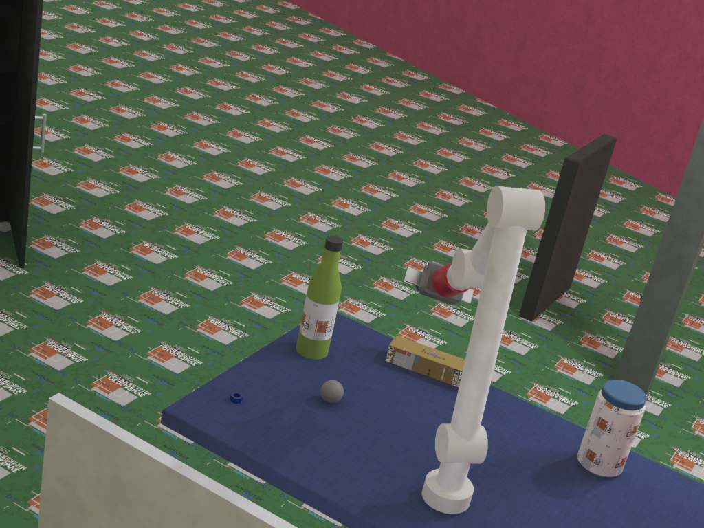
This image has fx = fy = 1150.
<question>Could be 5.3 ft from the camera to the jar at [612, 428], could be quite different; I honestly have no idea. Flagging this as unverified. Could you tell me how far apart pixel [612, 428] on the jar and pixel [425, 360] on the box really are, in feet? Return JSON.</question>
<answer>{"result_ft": 1.2}</answer>
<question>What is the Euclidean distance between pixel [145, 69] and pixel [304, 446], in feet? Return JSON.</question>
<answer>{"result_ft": 12.2}</answer>
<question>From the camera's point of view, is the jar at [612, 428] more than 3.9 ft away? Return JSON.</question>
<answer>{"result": true}</answer>
